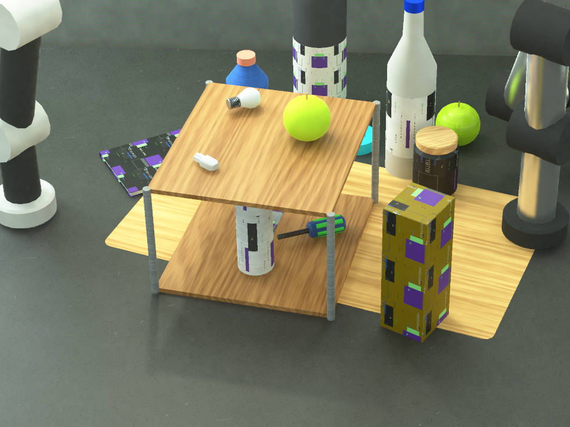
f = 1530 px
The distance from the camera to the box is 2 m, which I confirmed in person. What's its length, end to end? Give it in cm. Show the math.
Distance = 200.0 cm (as stated)
Edge pixels: (411, 338), (420, 185)
Size in pixels = √((420 - 411)² + (338 - 185)²) = 153 px
True size = distance · size in pixels / focal length = 200.0 · 153 / 1530 = 20.0 cm
